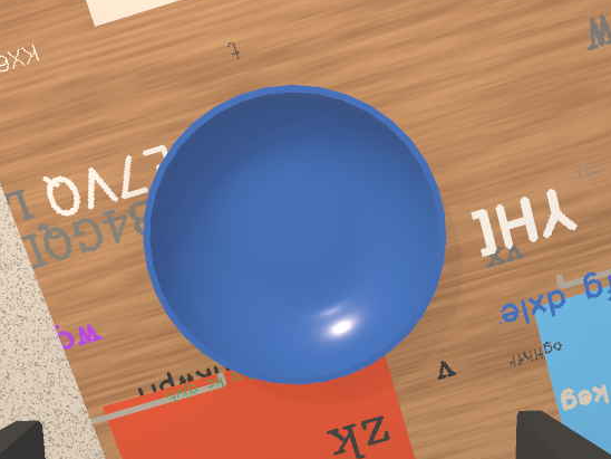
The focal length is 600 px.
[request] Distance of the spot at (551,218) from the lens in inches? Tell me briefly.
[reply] About 11.5 inches from the camera.
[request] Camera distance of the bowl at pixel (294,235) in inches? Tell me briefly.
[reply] I'd estimate 11.5 inches.
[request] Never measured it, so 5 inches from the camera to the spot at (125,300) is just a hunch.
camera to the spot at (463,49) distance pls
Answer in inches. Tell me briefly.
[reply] The camera is 11 inches from the spot at (463,49).
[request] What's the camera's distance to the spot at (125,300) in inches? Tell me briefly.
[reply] Maybe 11.9 inches.
